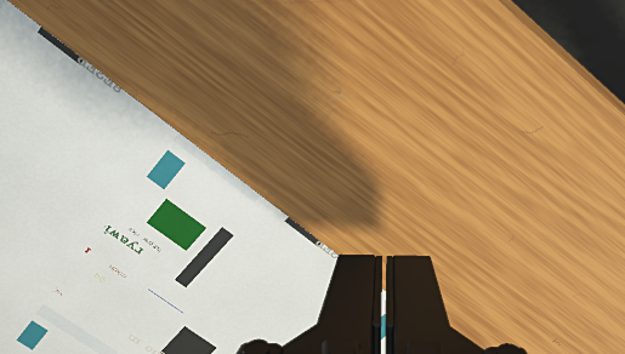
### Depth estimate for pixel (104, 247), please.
15.1cm

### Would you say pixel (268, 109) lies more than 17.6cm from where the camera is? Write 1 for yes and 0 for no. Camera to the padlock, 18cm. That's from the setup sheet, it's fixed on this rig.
0

